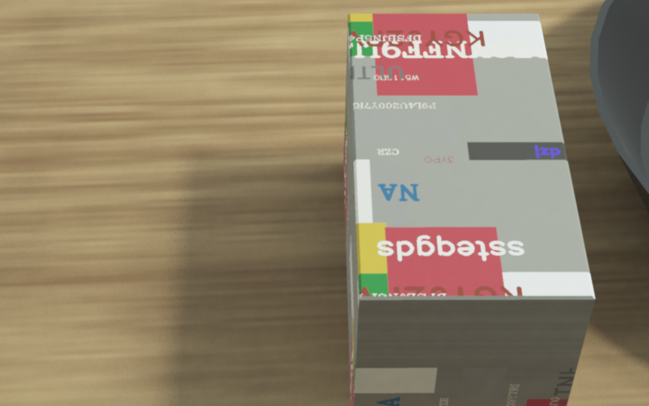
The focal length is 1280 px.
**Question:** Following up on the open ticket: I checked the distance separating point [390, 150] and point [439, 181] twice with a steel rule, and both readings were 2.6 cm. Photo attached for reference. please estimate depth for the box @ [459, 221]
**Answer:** 50.9 cm

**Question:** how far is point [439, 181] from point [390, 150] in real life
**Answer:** 2.6 cm

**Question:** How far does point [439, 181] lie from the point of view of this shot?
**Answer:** 52.4 cm

